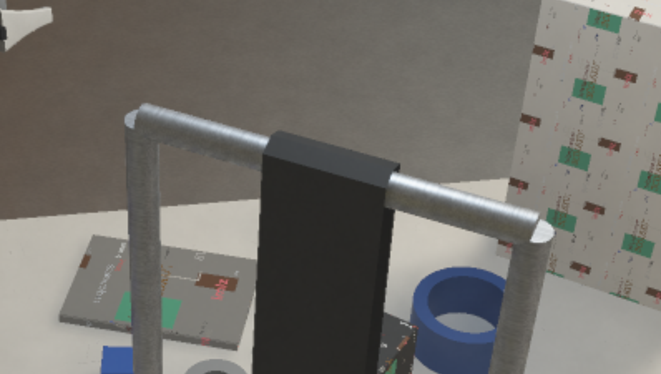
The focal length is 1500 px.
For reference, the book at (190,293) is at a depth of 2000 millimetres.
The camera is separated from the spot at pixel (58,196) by 3489 millimetres.
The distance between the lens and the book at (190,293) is 2000 millimetres.
